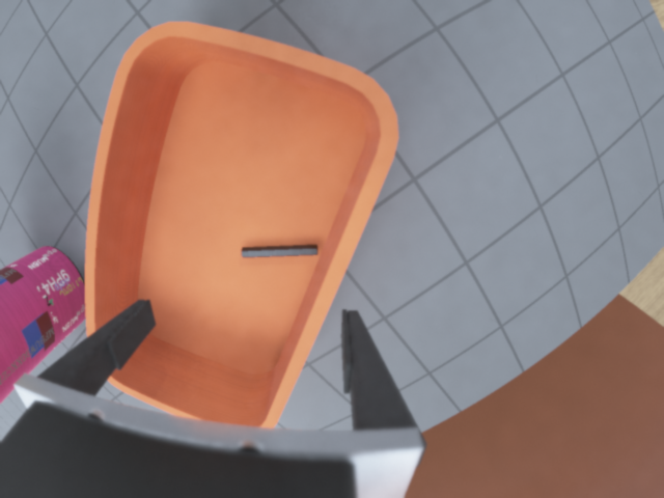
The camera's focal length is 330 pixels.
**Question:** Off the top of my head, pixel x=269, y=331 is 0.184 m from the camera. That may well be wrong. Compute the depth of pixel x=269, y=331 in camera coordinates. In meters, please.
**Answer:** I'd estimate 0.193 m.

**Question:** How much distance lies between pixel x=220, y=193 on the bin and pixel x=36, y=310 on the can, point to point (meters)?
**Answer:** It's about 0.137 m.

